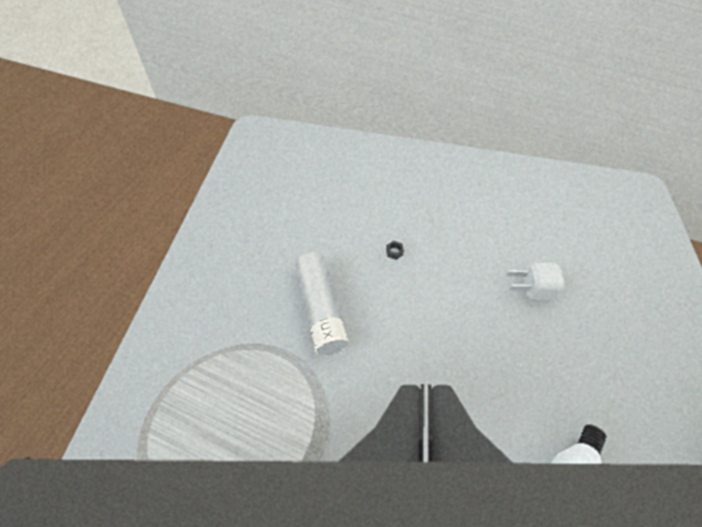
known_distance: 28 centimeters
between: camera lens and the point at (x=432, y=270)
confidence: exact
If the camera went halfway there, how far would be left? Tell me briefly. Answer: That would be 14 centimeters.
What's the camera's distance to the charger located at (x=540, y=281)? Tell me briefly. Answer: 25 centimeters from the camera.
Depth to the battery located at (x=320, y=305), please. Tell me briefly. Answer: 24.5 centimeters.
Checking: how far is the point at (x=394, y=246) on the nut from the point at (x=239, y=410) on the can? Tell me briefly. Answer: I get 18.9 centimeters.
